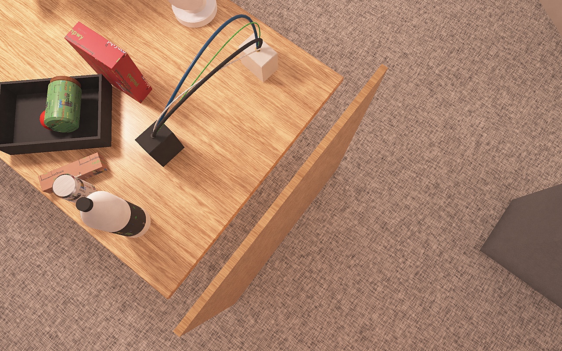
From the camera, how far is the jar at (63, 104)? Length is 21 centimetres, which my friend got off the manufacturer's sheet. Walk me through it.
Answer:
Actual size ≈ 21.0 cm (given)
Endpoints: (60, 131), (66, 76)
Size in pixels = √((66 - 60)² + (131 - 76)²) = 55 px
Focal length ≈ 410 px
Depth = focal length · actual size / size in pixels = 410 · 21.0 / 55 = 156.5 cm
